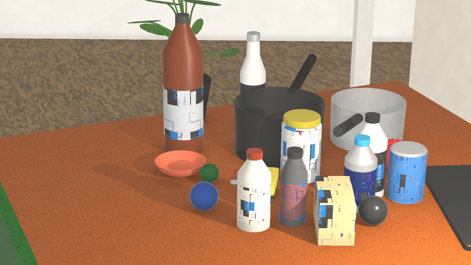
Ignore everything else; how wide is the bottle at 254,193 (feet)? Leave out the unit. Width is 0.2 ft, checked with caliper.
0.2

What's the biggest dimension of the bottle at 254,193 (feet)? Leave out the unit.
0.5

